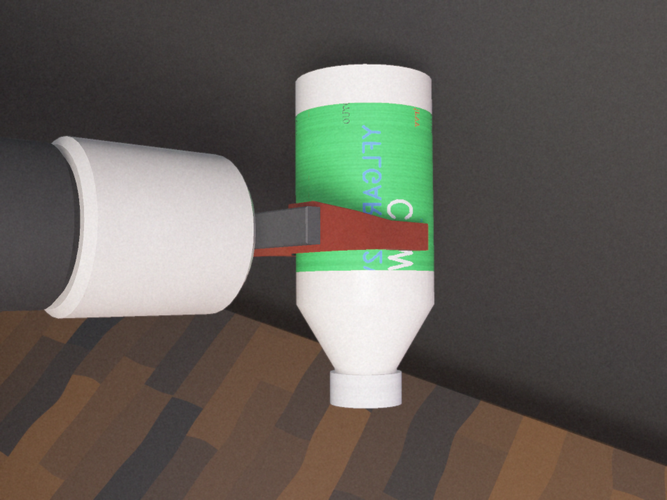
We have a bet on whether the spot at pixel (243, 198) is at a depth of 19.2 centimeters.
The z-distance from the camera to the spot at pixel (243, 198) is 26.3 centimeters.
